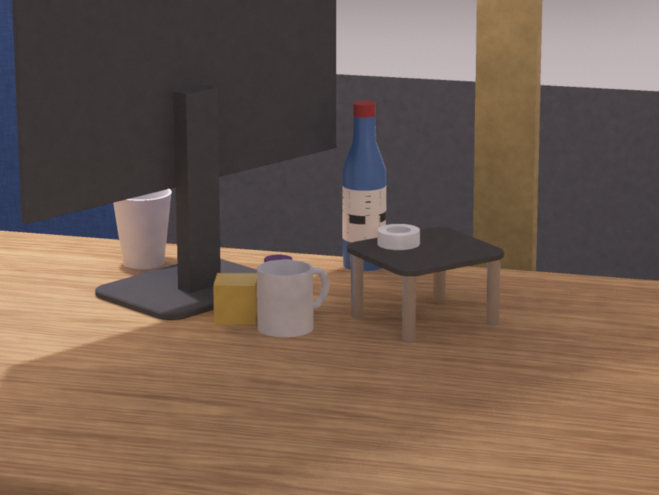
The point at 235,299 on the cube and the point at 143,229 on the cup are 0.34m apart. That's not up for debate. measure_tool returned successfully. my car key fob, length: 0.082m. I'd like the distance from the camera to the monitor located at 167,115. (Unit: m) about 3.62m
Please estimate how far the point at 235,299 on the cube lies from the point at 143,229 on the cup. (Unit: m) 0.34m
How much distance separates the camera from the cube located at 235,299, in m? about 3.56m
